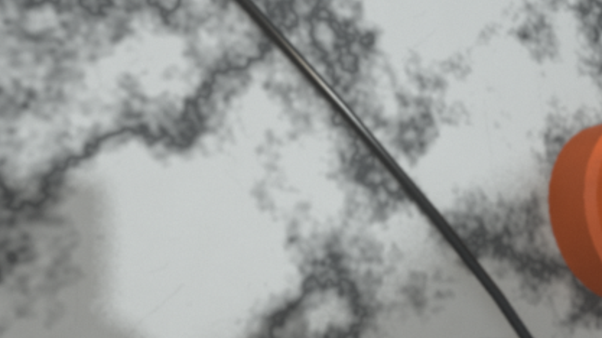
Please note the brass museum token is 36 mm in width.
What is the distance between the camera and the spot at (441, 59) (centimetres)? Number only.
21.6
